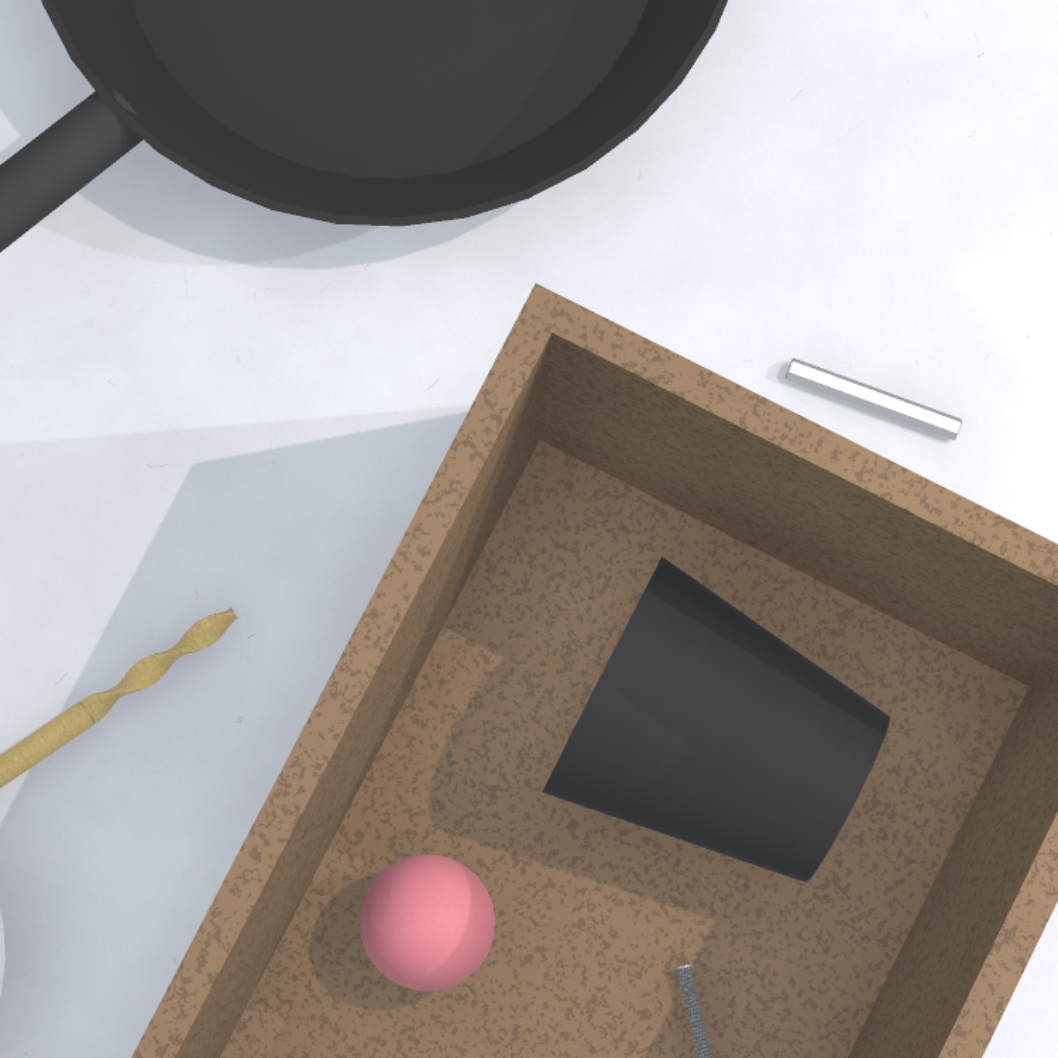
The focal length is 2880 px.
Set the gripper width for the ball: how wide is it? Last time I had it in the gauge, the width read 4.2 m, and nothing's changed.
It looks closer to 4.2cm, so I'd double-check that 4.2 m.

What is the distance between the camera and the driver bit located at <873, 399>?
approx. 95.2cm

